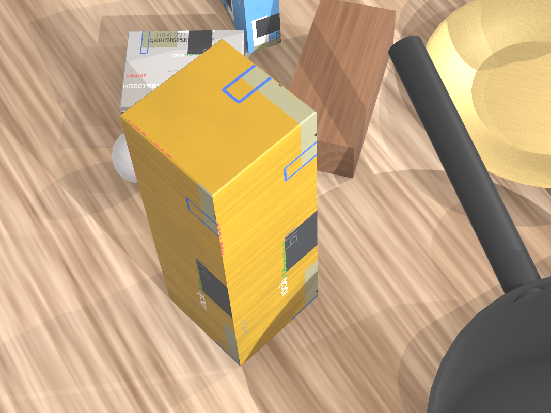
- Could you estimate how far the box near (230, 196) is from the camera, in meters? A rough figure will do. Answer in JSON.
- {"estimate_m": 0.51}
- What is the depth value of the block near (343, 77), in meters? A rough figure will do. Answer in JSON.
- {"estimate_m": 0.74}
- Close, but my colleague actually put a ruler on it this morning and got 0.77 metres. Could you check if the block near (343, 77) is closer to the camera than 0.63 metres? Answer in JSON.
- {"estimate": false}
